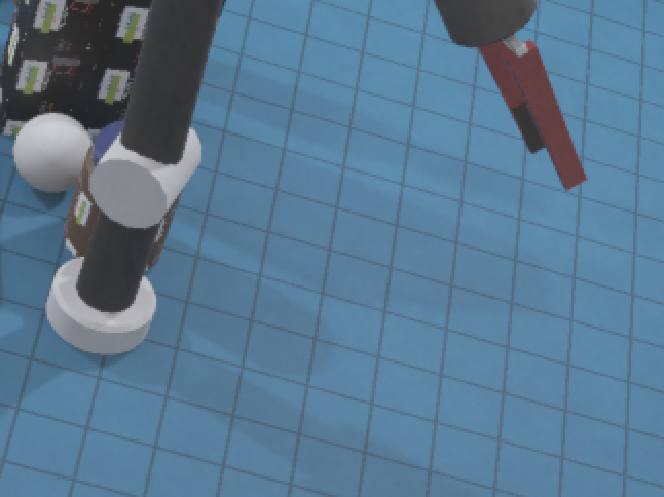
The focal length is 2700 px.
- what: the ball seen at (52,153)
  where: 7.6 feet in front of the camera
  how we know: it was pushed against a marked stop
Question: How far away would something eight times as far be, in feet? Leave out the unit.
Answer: 60.8

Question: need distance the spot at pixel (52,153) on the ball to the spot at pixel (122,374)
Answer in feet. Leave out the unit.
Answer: 0.7

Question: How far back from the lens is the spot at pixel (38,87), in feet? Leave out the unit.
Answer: 7.8

